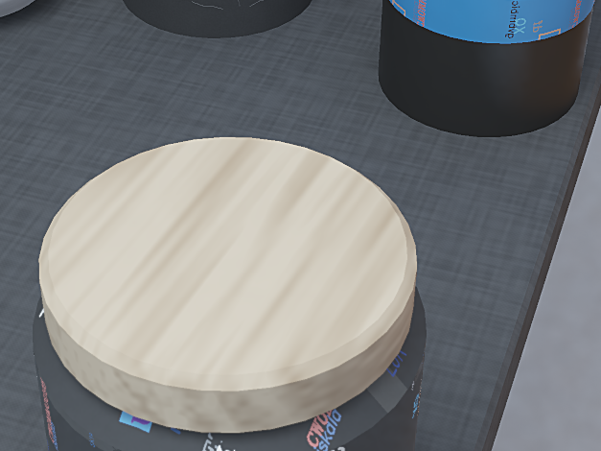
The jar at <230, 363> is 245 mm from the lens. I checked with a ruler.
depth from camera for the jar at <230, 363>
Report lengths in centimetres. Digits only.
24.5
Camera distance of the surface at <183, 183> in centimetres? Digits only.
28.3
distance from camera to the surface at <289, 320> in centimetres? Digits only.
25.4
